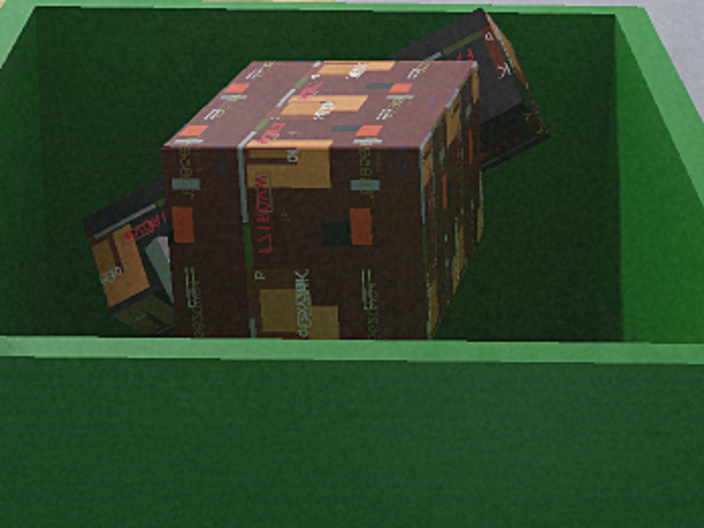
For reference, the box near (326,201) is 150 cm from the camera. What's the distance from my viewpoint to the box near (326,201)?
The camera is 150 cm from the box near (326,201).
